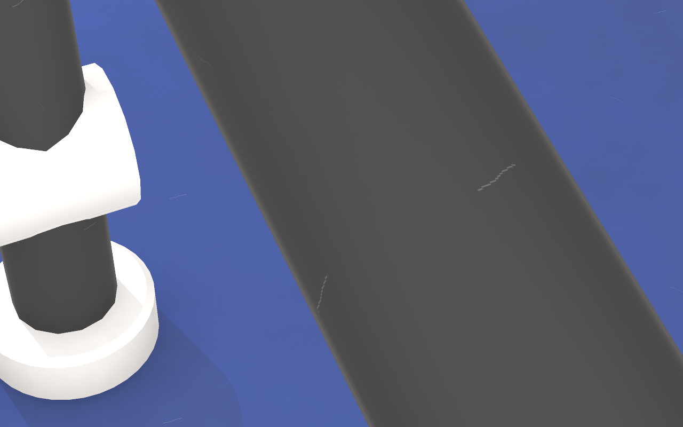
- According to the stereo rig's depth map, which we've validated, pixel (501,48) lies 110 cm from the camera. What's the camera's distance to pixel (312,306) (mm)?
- The range from the camera to pixel (312,306) is 298 millimetres.
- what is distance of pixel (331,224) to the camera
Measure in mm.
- The camera sees pixel (331,224) at a depth of 284 millimetres.
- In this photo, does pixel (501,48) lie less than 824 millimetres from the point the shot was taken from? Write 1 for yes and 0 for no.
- 0
